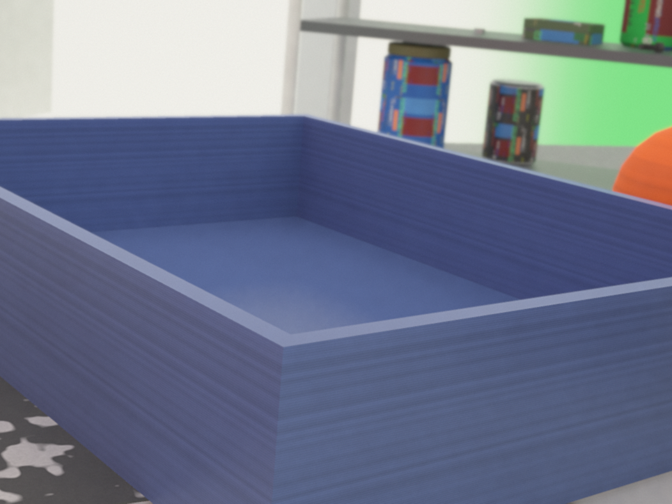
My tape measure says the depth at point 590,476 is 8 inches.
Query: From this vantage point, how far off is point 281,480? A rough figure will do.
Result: about 6 inches
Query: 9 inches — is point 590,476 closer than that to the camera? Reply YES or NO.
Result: YES
